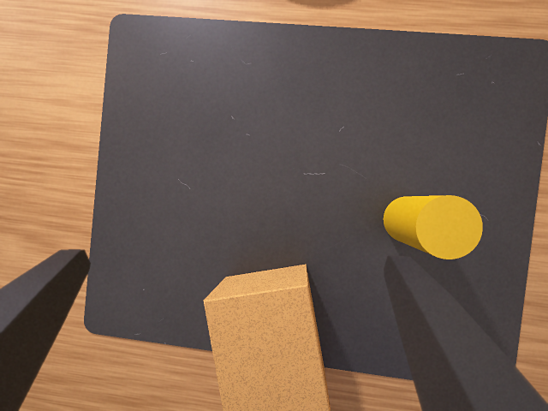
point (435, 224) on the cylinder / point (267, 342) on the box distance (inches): 4.4
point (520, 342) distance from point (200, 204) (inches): 10
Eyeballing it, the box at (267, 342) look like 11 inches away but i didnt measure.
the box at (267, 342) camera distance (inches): 7.2
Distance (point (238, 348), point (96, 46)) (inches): 9.8
